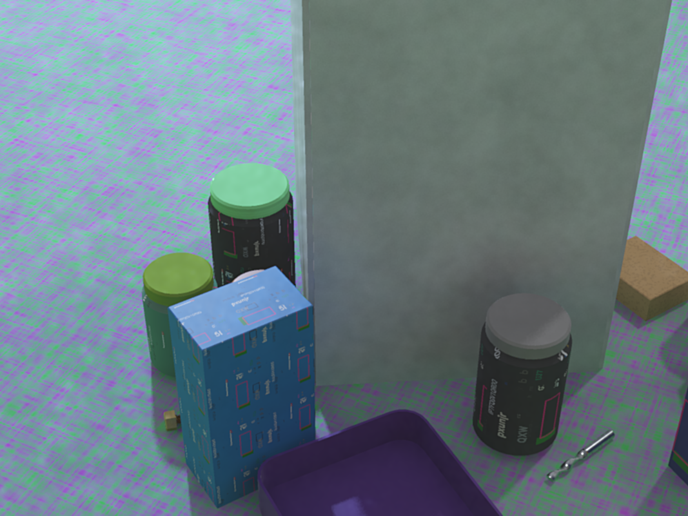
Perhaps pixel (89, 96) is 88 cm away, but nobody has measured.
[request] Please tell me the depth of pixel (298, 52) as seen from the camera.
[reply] 98.5 cm or so.
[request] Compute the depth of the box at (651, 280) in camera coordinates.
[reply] It's roughly 116 cm from the lens.
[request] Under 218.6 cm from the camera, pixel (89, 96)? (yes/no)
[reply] Yes.
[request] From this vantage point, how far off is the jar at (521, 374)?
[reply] Roughly 95.3 cm from the viewpoint.
